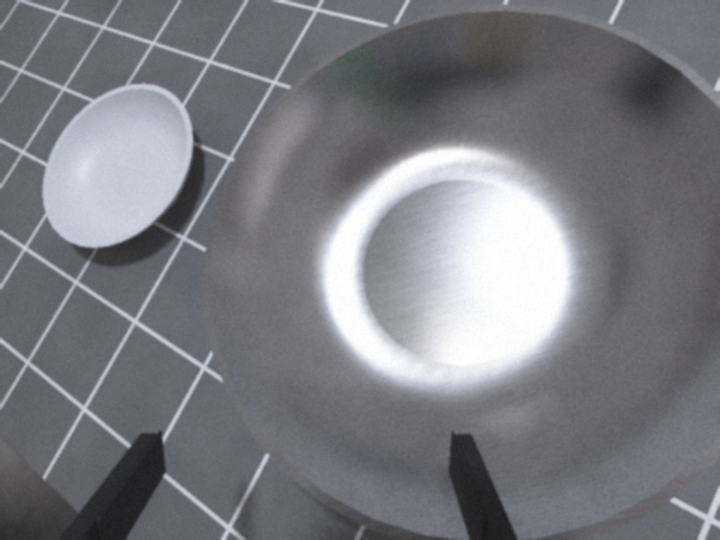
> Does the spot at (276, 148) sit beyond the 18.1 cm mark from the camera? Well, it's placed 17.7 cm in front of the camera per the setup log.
No.
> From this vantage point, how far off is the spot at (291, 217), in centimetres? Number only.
18.3
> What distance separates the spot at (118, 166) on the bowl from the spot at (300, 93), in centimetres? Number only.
12.4
